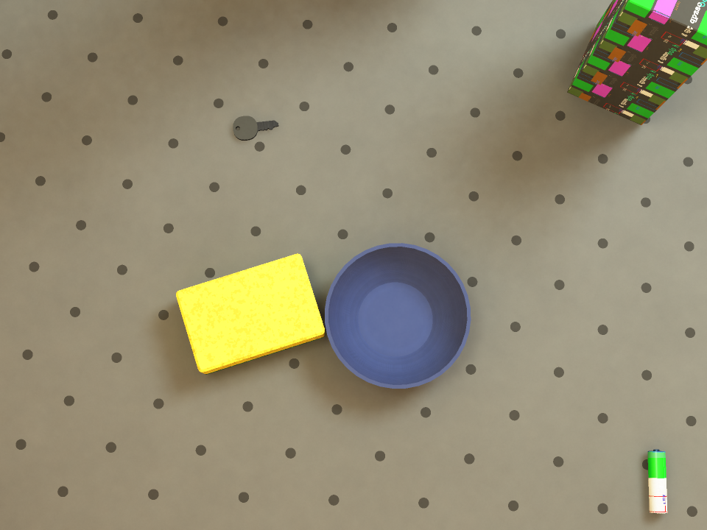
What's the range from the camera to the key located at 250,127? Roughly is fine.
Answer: 98 cm.
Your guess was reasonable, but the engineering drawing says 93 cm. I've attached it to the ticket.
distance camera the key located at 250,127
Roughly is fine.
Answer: 93 cm.
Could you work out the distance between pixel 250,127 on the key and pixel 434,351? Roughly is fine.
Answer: 23 cm.
